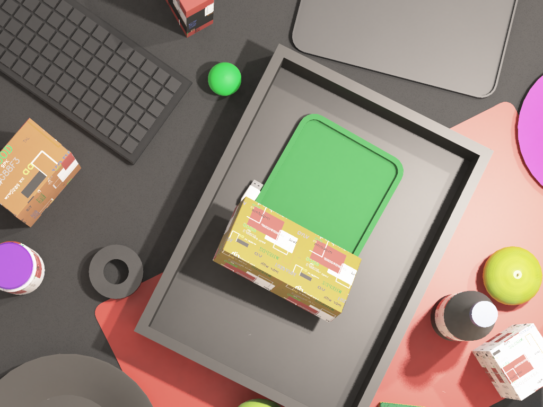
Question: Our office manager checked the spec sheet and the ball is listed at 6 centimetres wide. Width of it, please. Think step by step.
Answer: True size ≈ 6.0 cm (your figure)
No estimate is needed, so the answer is 6.0 cm.
